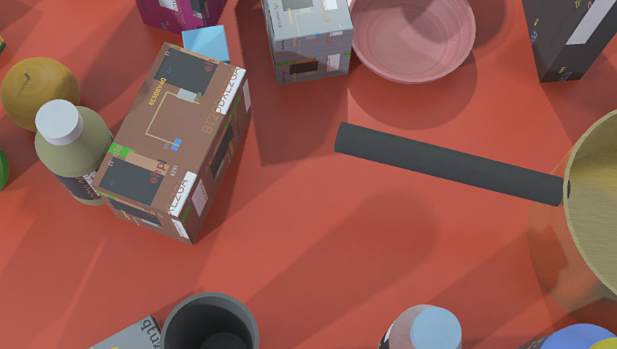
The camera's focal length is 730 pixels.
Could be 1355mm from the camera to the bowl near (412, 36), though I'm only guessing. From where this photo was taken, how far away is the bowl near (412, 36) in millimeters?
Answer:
668
